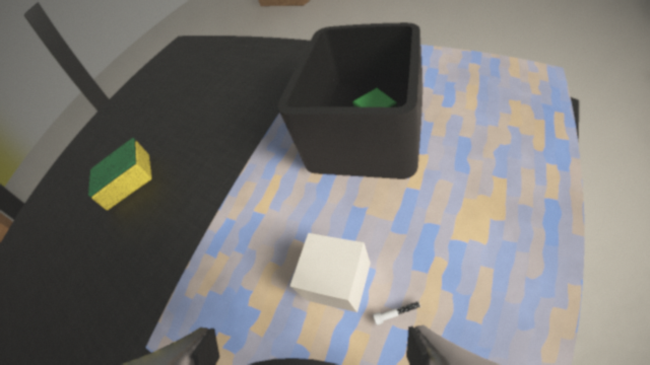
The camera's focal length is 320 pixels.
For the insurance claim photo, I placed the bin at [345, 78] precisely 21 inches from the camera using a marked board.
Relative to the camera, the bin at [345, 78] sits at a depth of 21 inches.
